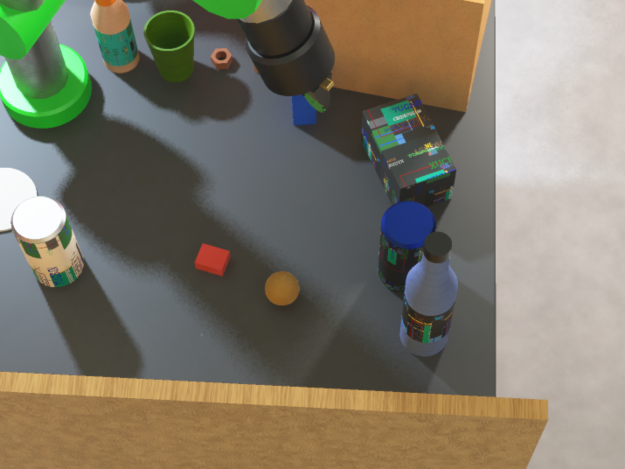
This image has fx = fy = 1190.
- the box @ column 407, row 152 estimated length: 0.14 m
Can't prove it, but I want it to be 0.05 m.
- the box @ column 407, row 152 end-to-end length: 0.14 m
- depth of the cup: 1.64 m
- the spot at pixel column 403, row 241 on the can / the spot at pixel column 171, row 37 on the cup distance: 0.49 m
